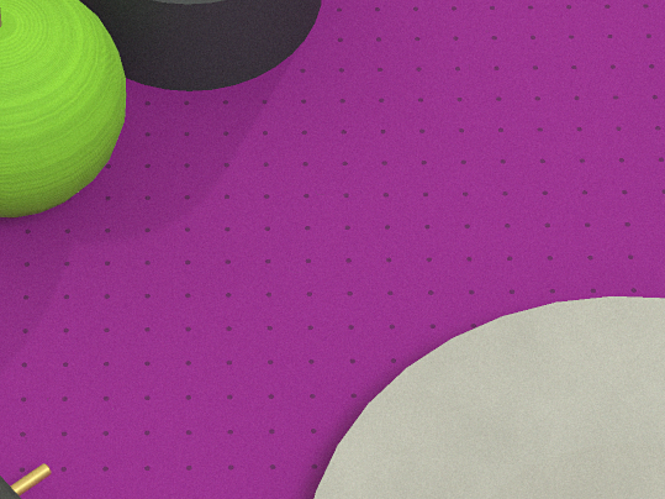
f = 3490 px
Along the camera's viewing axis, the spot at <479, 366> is 1.143 meters out.
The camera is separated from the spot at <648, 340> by 1.151 meters.
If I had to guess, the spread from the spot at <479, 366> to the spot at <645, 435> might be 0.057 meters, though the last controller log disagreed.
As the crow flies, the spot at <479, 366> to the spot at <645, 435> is 0.059 meters.
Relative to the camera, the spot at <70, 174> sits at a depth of 1.157 meters.
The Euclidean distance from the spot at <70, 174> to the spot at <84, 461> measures 0.096 meters.
